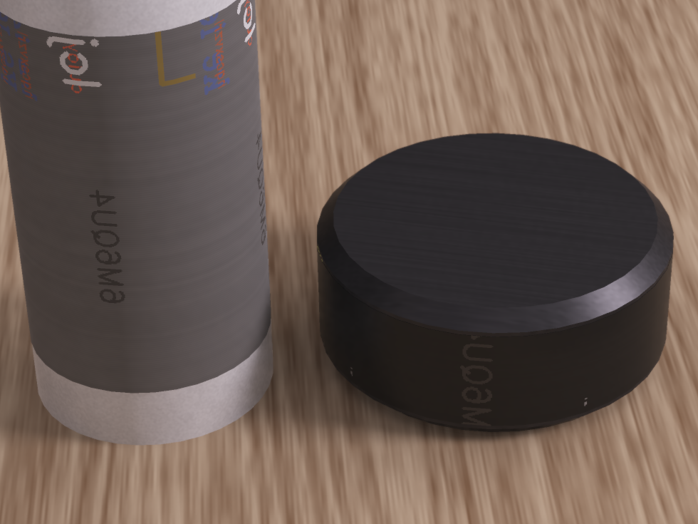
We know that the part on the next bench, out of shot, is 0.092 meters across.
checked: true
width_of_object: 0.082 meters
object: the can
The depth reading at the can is 0.456 meters.
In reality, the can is 0.082 meters wide.
